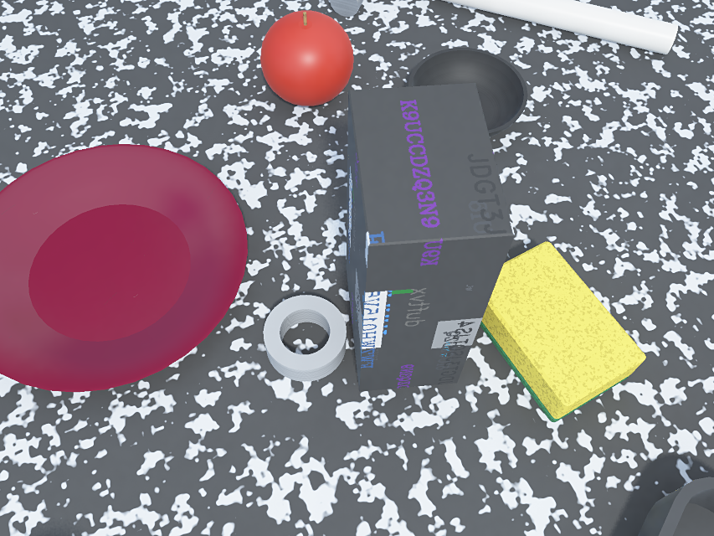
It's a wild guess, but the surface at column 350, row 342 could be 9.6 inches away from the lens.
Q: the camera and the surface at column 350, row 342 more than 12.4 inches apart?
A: Yes
